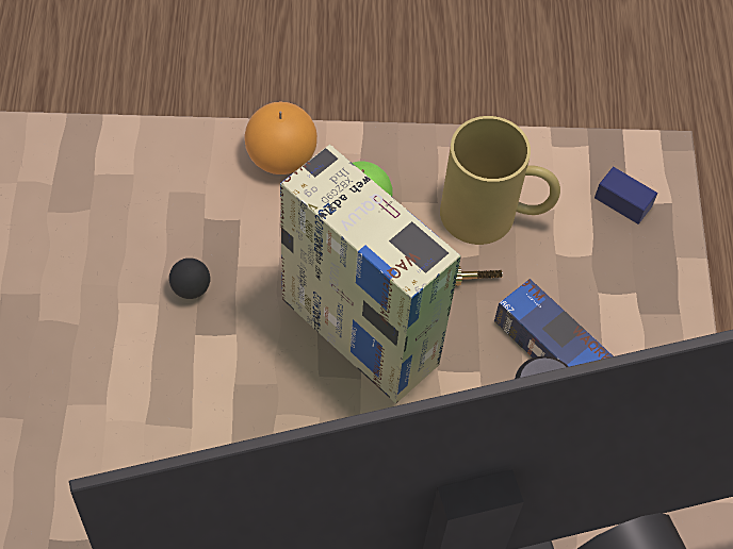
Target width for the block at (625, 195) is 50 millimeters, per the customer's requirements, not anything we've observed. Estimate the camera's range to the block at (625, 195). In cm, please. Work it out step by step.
True size ≈ 3.6 cm
Opposite edges: (616, 211), (634, 180)
Size in pixels = √((634 - 616)² + (211 - 180)²) = 36 px
Focal length ≈ 1420 px
Depth = focal length × true size / size in pixels = 1420 × 3.6 / 36 = 142.0 cm
